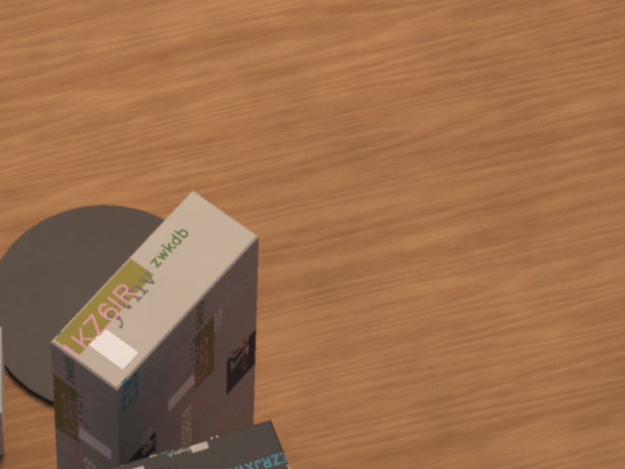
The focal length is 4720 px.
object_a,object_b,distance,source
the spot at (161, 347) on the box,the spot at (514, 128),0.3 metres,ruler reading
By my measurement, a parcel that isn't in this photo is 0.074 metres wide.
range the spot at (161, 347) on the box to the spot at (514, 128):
0.3 metres
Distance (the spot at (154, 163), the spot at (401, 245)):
0.1 metres
